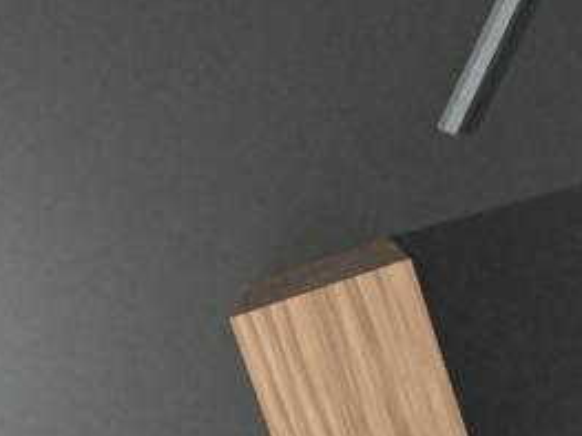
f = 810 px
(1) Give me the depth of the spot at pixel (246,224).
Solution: Approx. 25.4 centimeters
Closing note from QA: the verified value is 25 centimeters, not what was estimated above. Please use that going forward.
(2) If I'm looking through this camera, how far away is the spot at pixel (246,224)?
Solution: 25 centimeters
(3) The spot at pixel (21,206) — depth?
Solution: Approx. 25.3 centimeters
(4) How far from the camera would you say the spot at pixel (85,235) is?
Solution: Approx. 25.2 centimeters
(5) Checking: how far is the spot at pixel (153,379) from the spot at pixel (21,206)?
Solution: Approx. 6.8 centimeters
